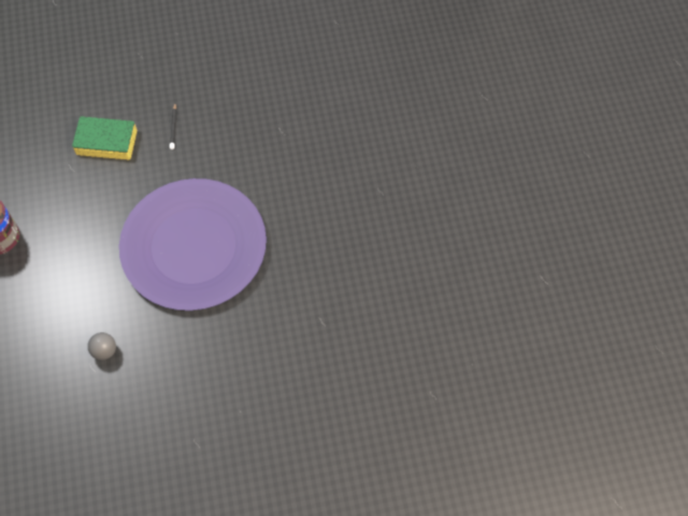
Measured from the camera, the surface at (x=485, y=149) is 166 cm away.
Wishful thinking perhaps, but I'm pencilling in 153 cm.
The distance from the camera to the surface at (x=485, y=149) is 166 cm.
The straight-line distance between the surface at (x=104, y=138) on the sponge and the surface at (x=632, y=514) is 103 cm.
